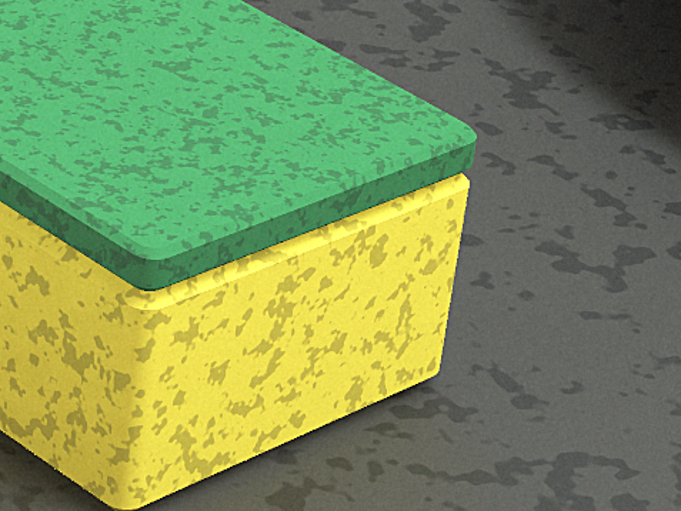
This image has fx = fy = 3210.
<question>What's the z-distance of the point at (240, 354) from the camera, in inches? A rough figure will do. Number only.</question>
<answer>16</answer>
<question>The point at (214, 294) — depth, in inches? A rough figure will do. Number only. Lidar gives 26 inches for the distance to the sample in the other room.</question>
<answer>16</answer>
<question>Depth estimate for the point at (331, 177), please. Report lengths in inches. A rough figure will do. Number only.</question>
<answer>16</answer>
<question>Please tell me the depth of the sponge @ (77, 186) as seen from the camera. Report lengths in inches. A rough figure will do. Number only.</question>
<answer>16</answer>
